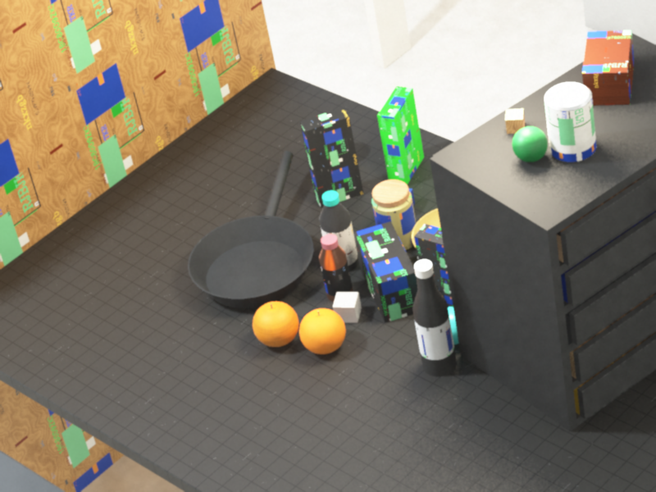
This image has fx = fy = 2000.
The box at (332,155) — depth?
Around 3.84 metres
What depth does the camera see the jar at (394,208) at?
Around 3.7 metres
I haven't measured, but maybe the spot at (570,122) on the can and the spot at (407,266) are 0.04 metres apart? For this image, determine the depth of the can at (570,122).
Around 3.13 metres
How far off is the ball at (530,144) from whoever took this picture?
Around 3.17 metres
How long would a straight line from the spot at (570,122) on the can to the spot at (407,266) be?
Around 0.56 metres
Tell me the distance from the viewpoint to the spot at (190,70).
Around 4.13 metres
